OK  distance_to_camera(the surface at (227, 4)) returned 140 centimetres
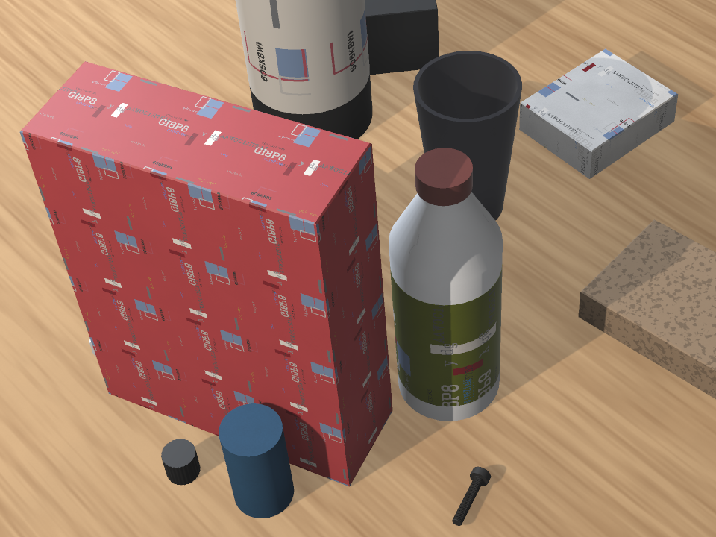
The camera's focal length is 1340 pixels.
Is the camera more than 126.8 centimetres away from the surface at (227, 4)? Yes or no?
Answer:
Yes.
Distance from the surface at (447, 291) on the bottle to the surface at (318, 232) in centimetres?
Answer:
15.5 centimetres.
